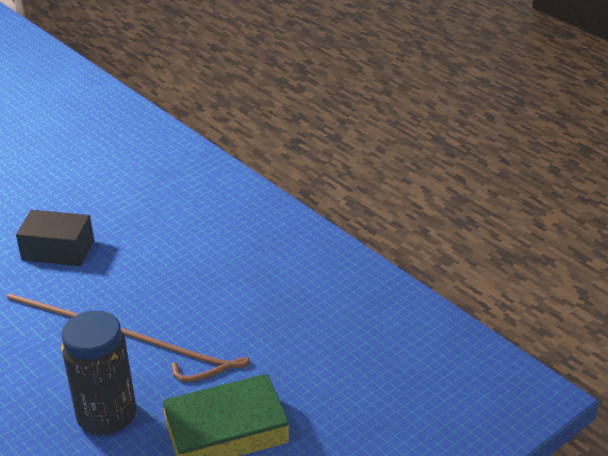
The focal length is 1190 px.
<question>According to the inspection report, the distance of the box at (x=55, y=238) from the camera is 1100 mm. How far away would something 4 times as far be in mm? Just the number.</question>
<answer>4400</answer>
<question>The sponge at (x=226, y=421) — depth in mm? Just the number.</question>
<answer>925</answer>
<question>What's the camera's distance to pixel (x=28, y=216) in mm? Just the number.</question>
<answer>1127</answer>
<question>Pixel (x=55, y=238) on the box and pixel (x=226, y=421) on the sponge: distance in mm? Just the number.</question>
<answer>280</answer>
